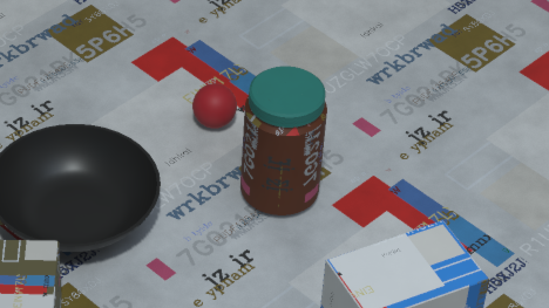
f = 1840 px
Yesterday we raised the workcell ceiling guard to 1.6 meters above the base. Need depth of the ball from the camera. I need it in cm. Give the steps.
Real span ≈ 3.8 cm
Edge pixels: (199, 121), (229, 90)
Span in pixels = √((229 - 199)² + (121 - 90)²) = 43 px
Distance from the camera = focal length × real span / span in pixels = 1840 × 3.8 / 43 = 162.6 cm
